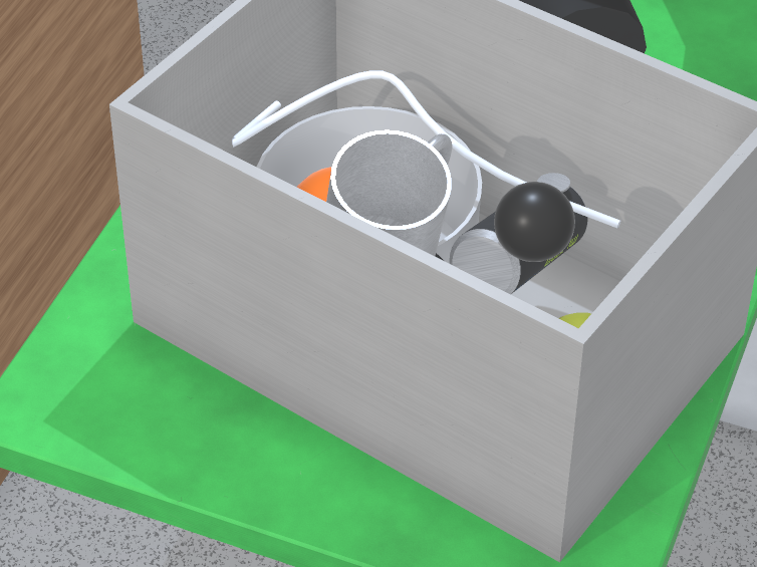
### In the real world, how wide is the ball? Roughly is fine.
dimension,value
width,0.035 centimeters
That 0.035 centimeters doesn't fit this picture. I'd estimate 5 centimeters.

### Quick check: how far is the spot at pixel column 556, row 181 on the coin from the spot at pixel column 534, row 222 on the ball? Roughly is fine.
Somewhere around 14 centimeters.

